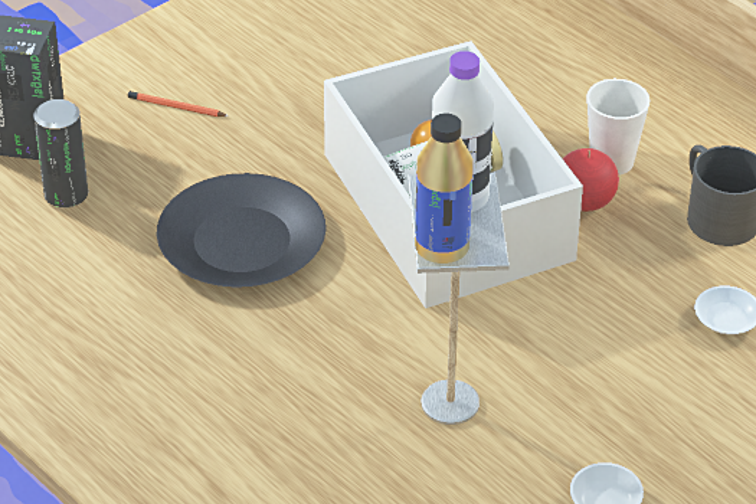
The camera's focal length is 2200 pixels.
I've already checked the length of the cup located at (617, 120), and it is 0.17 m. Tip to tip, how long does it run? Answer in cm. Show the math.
True size = 17.0 cm (given)
Answer: 17.0 cm
